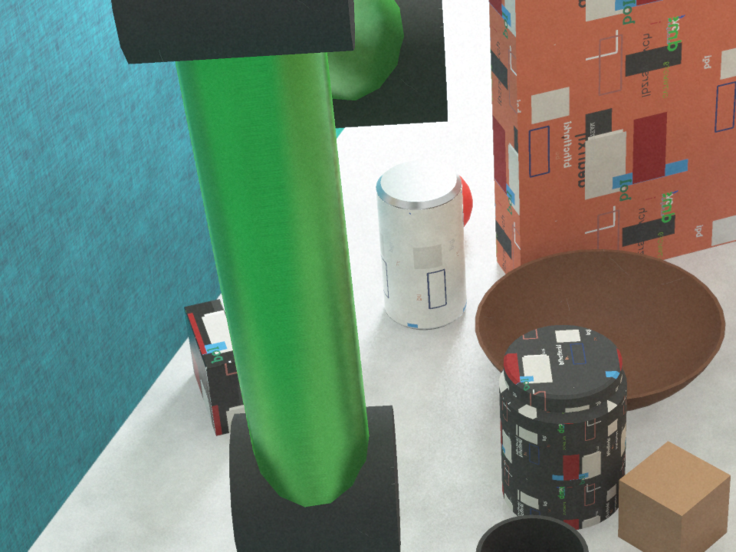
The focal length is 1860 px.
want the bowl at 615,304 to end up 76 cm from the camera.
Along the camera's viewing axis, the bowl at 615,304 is 145 cm out.
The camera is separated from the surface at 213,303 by 140 cm.
